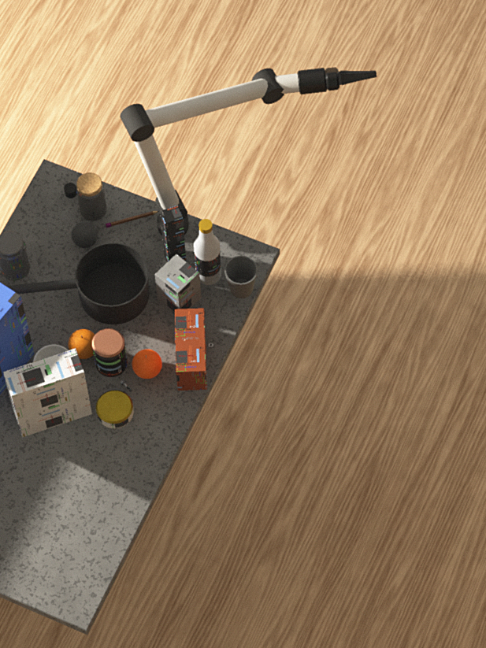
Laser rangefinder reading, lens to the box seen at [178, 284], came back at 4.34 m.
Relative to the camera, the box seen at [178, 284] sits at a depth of 4.34 m.
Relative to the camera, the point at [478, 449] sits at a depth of 5.17 m.
